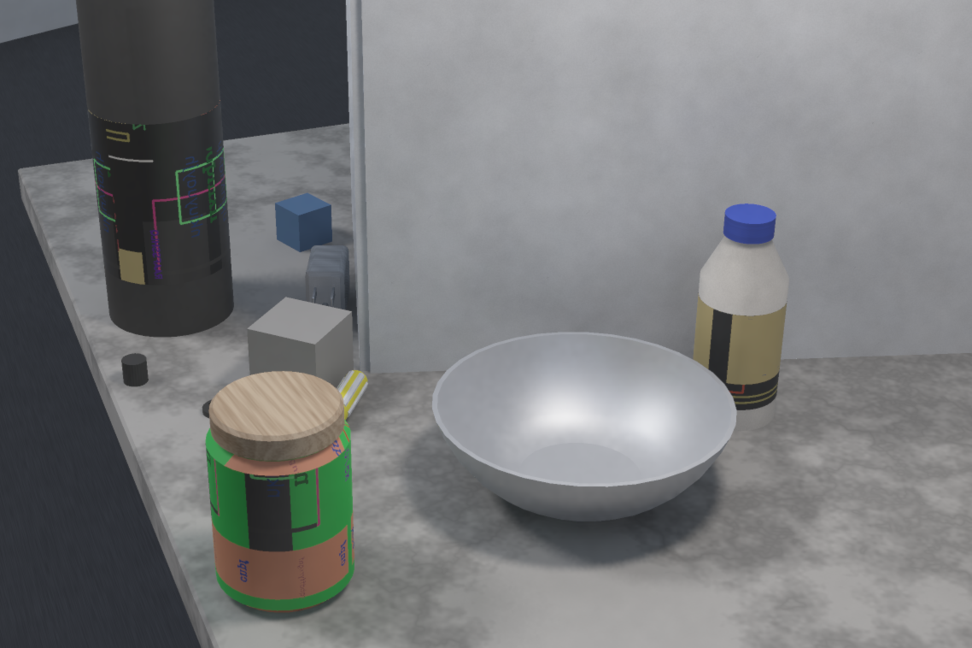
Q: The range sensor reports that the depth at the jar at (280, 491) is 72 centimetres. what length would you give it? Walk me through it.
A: Distance ~ 72.0 cm (from the question)
Edges: (272, 372), (291, 611)
Size in pixels = sqrt((291 - 272)**2 + (611 - 372)**2) = 240 px
Focal length ~ 1620 px
Actual size = distance * size in pixels / focal length = 72.0 * 240 / 1620 = 10.7 cm
